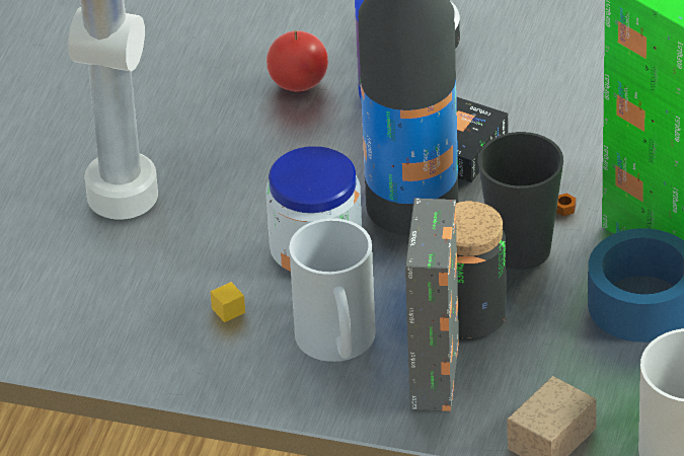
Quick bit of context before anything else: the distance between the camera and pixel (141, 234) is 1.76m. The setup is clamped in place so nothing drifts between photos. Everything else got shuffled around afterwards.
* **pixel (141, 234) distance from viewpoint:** 1.76m
